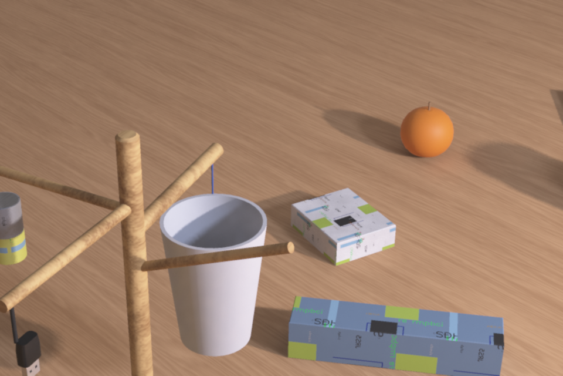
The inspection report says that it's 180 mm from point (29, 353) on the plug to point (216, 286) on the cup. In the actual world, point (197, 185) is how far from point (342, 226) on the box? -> Roughly 207 mm.
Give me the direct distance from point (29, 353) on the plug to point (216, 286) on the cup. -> 180 mm.
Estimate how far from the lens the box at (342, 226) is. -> Roughly 1109 mm.
